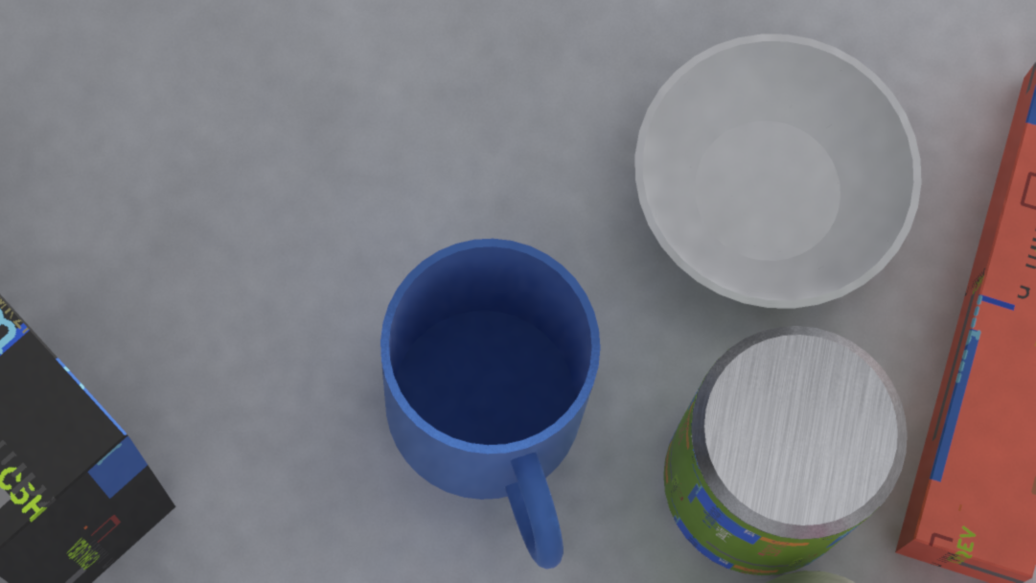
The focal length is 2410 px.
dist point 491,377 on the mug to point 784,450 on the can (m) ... 0.151
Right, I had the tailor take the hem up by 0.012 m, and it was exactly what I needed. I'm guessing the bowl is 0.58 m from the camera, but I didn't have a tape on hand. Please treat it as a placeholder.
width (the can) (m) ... 0.072
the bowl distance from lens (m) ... 0.959
